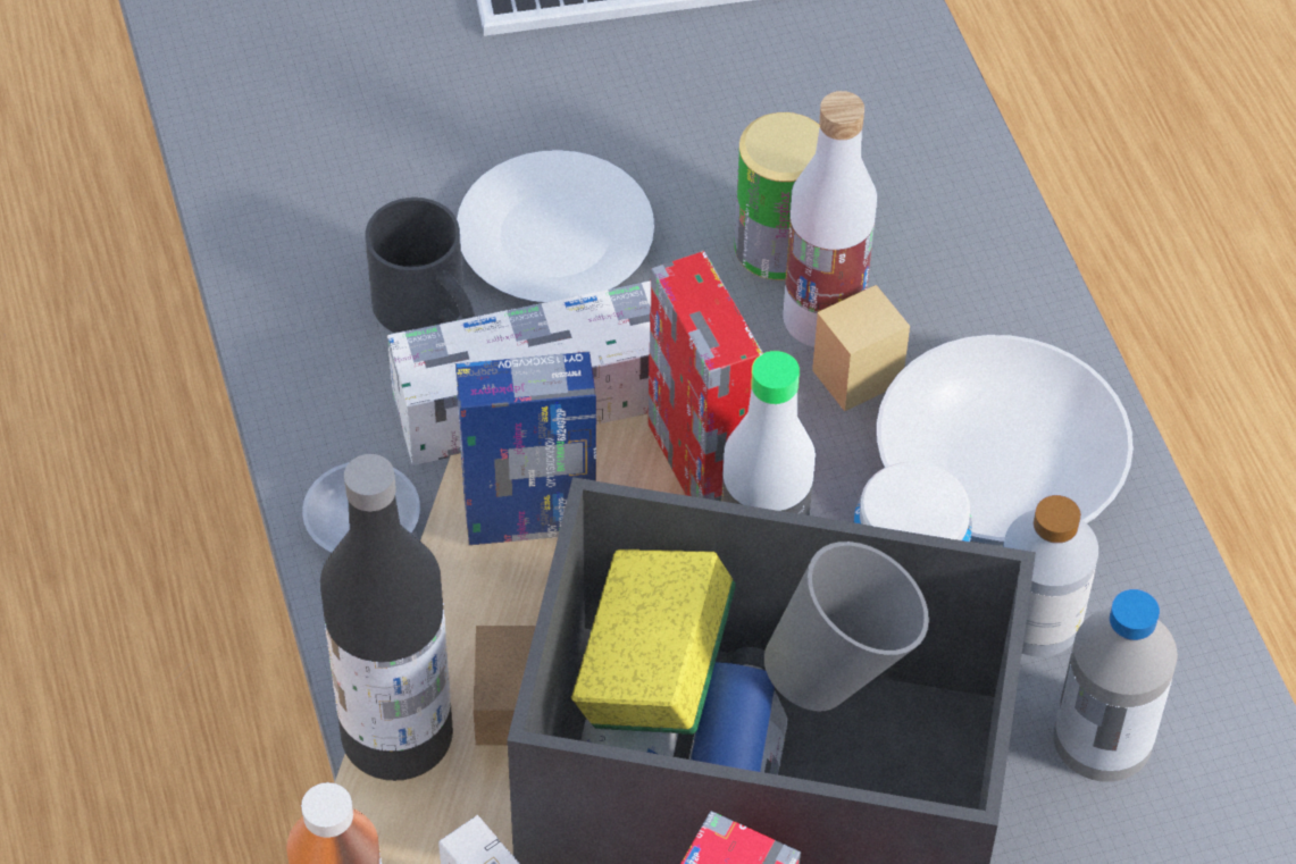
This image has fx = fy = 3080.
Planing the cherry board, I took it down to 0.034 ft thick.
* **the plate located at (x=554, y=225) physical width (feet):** 0.5
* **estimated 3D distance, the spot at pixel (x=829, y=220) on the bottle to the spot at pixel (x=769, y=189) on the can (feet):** 0.3
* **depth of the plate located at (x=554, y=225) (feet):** 7.7
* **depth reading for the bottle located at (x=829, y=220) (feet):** 7.1
